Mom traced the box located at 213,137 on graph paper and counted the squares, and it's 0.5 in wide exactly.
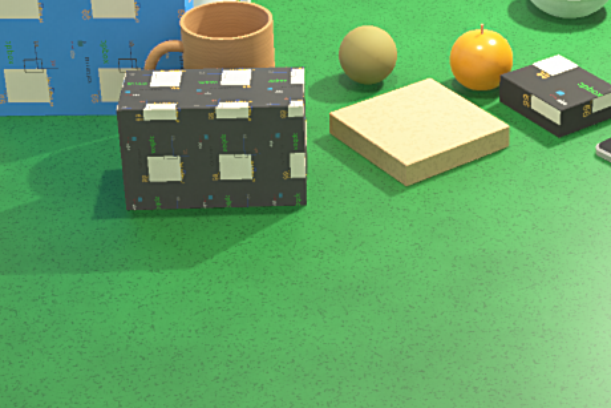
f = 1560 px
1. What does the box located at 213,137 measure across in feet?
About 0.5ft, going by the photo. Is 0.5 in a typo?
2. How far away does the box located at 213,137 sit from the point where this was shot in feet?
4.2ft.
